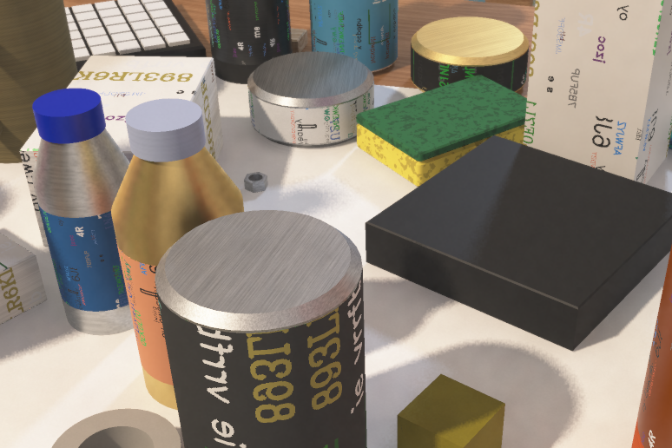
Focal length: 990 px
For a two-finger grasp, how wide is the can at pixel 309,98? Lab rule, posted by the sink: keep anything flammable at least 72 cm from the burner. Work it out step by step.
Distance ≈ 65.4 cm
Endpoints: (248, 99), (373, 99)
Size in the image = 373 - 248 = 125 px
True size = distance × size in the image / focal length = 65.4 × 125 / 990 = 8.3 cm
